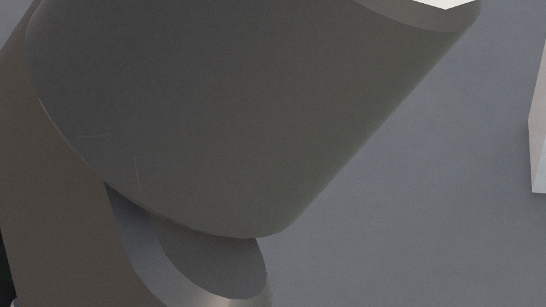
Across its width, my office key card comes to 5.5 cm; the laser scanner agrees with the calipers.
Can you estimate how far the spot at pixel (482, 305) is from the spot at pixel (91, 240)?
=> My estimate is 169.1 cm.
